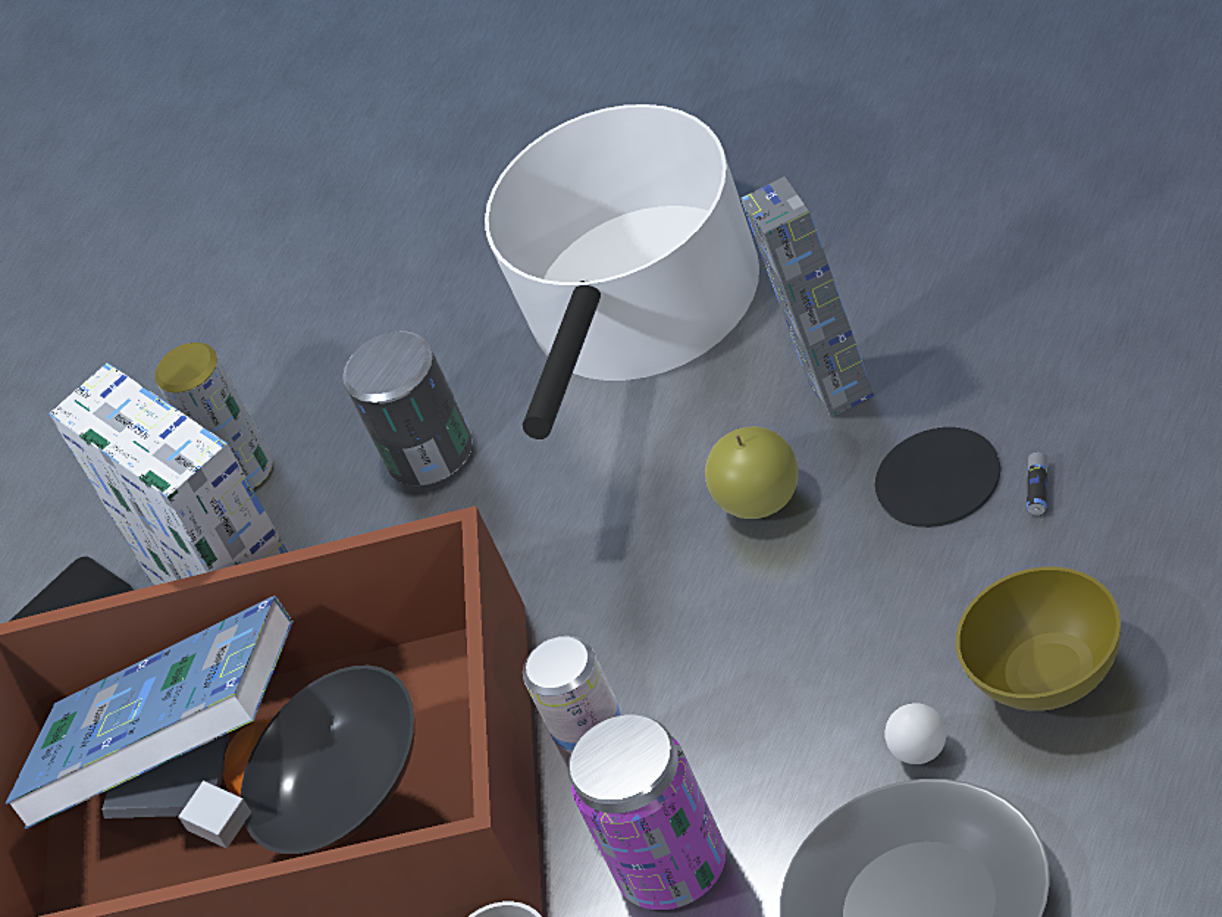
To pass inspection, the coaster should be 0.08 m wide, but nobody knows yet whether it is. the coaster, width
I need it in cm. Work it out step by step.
Depth ~ 260.7 cm
Opposite edges: (876, 477), (999, 477)
Apparent span = 999 - 876 = 123 px
Focal length ~ 3470 px
Real span = depth * apparent span / focal length = 260.7 * 123 / 3470 = 9.2 cm
